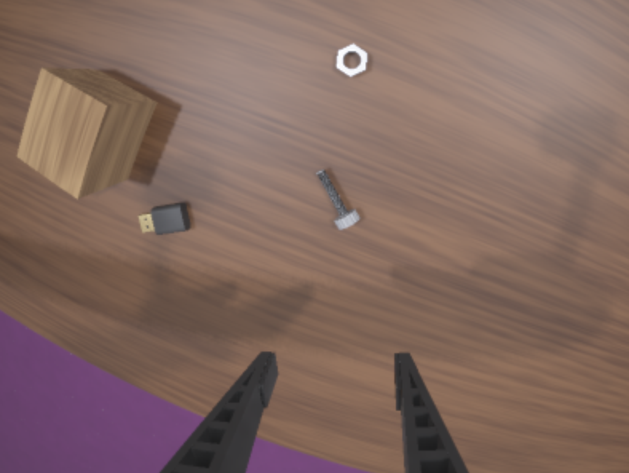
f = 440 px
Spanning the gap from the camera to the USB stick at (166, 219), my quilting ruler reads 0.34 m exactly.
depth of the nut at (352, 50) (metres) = 0.282
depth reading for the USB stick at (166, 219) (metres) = 0.34
